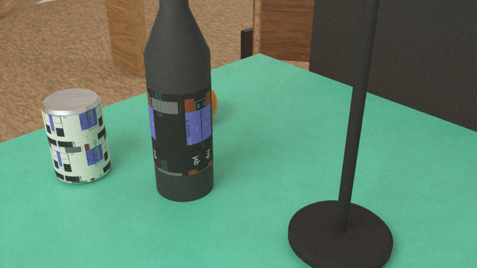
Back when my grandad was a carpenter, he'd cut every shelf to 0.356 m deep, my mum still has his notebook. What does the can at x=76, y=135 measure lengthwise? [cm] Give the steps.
Distance from the camera ≈ 63.9 cm
Edges: (67, 89), (88, 182)
Apparent size = √((88 − 67)² + (182 − 89)²) = 95 px
Focal length ≈ 490 px
True size = distance from the camera × apparent size / focal length = 63.9 × 95 / 490 = 12.4 cm
